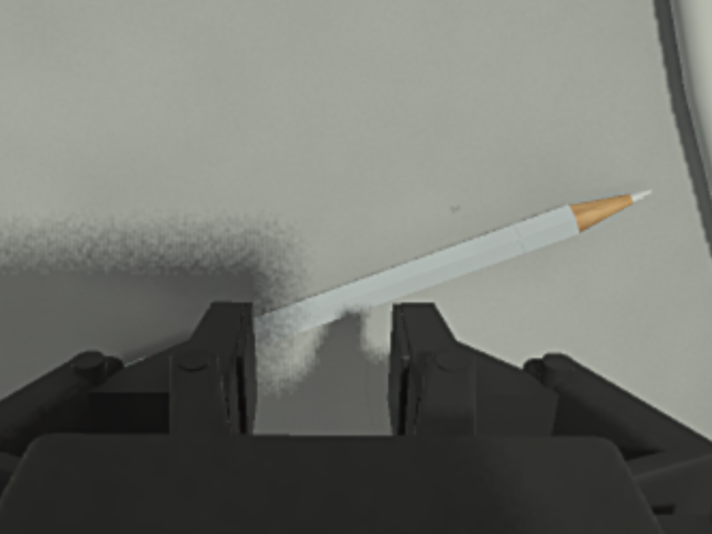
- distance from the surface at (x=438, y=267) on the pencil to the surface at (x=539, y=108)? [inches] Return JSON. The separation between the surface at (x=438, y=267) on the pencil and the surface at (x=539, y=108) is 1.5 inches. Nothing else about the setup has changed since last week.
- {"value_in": 1.5}
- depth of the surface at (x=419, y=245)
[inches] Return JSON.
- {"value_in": 6.3}
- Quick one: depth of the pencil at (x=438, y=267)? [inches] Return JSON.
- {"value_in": 6.1}
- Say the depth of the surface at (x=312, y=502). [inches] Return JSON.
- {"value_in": 2.5}
